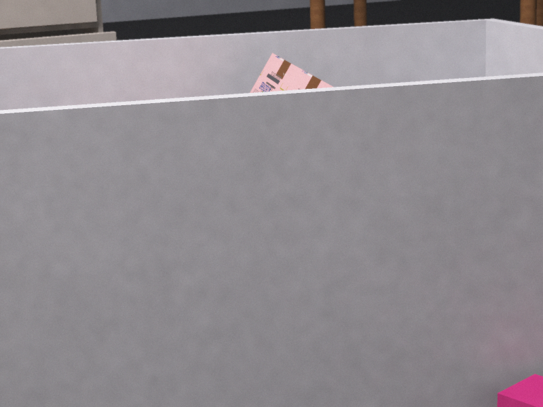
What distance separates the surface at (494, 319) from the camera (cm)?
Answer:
roughly 63.1 cm
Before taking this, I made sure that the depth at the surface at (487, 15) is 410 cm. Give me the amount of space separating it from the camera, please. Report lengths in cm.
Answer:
410 cm
